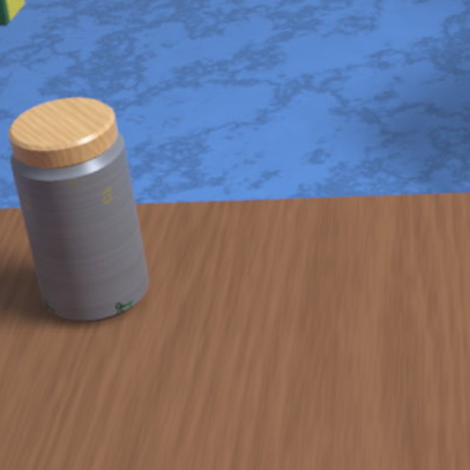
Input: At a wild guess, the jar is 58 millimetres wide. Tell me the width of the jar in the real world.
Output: 66 millimetres
